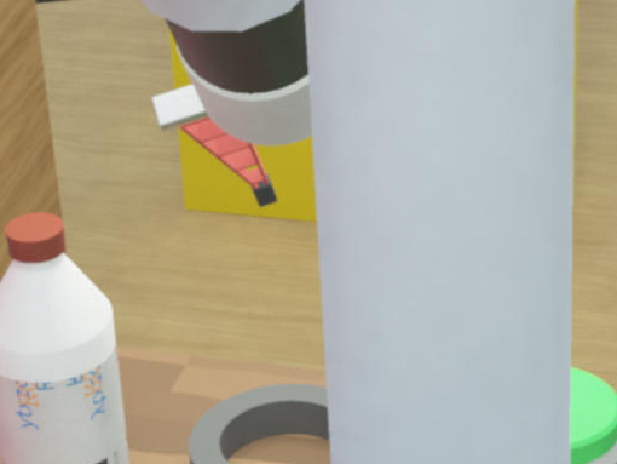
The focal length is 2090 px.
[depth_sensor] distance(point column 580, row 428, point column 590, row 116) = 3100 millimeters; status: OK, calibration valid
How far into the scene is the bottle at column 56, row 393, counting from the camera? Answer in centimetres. 149 cm
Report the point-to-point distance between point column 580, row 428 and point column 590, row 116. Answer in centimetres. 310 cm
